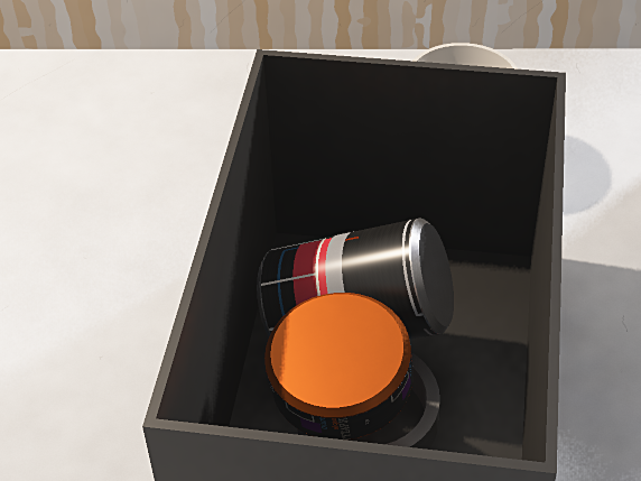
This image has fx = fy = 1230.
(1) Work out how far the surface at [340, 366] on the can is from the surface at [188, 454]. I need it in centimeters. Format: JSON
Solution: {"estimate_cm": 12.2}
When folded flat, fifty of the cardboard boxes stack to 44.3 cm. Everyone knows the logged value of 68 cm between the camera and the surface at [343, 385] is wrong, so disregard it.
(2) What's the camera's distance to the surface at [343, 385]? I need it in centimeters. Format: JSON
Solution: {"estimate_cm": 69.4}
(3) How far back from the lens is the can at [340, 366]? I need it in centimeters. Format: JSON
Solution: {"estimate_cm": 70.2}
